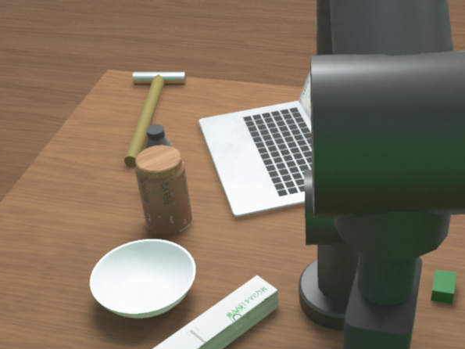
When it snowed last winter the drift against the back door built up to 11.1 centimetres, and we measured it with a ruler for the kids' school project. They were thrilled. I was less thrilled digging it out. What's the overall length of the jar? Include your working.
Depth ≈ 120.8 cm
Opposite edges: (155, 145), (172, 233)
Apparent span = √((172 − 155)² + (233 − 145)²) = 90 px
Focal length ≈ 750 px
Real span = depth × apparent span ÷ focal length = 120.8 × 90 ÷ 750 = 14.5 cm
